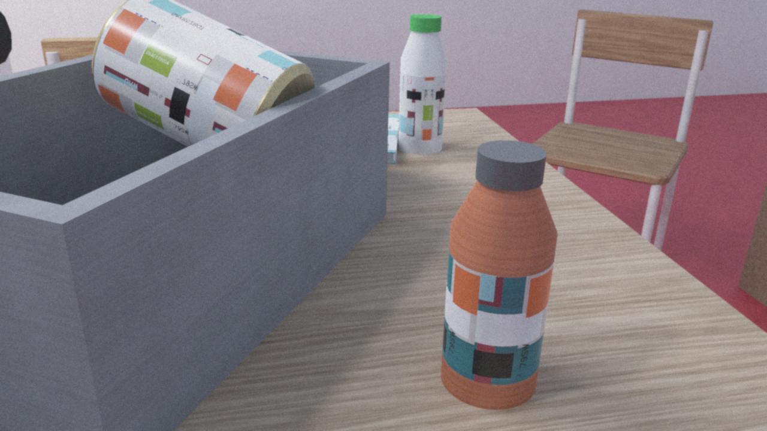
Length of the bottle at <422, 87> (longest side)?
Approximately 13.3 centimetres

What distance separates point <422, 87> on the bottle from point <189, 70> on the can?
Approximately 31 centimetres

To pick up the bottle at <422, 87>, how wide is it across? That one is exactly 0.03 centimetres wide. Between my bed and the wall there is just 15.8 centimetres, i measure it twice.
0.03 centimetres can't be right. It looks like about 4.3 centimetres.

